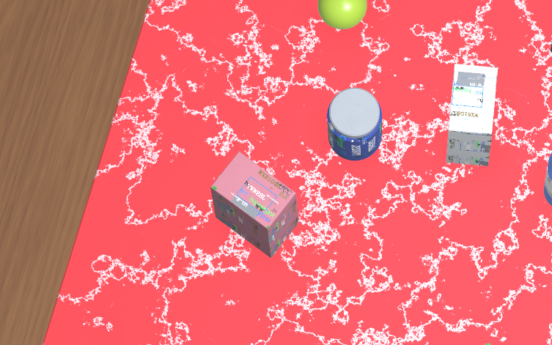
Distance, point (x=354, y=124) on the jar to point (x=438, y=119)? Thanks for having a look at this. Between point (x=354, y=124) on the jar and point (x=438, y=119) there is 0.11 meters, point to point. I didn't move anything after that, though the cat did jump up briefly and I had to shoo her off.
0.11 meters
